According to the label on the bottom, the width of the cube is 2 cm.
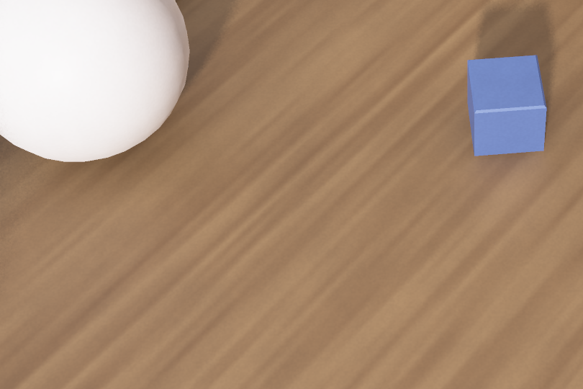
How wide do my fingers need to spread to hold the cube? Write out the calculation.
True size = 2.0 cm (from the question)
Answer: 2.0 cm
